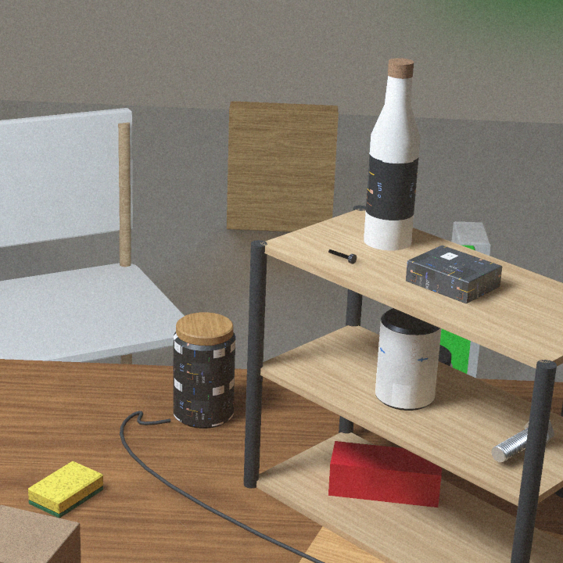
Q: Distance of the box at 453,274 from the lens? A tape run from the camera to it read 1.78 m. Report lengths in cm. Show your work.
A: Depth = 178.0 cm, as given
So the depth is 178.0 cm.
